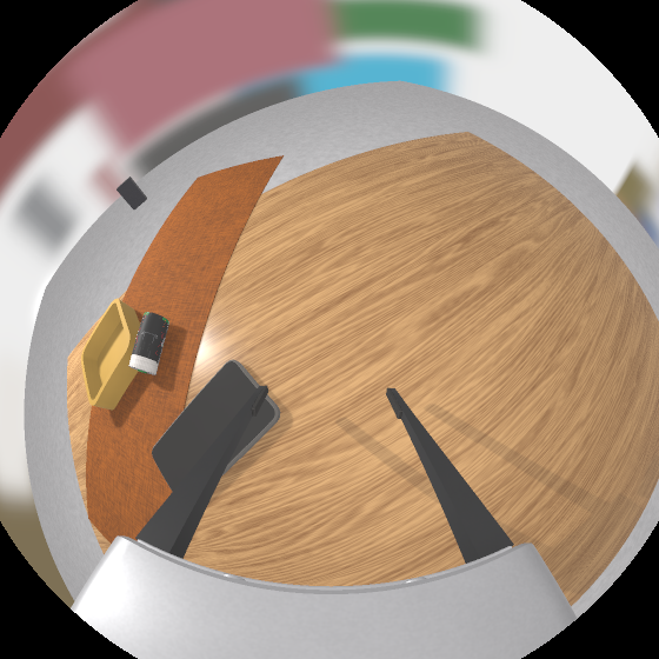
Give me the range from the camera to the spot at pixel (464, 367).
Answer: 0.167 m.
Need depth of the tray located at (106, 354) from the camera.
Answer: 0.232 m.
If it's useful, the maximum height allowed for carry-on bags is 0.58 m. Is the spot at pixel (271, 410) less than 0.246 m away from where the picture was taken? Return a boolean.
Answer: True
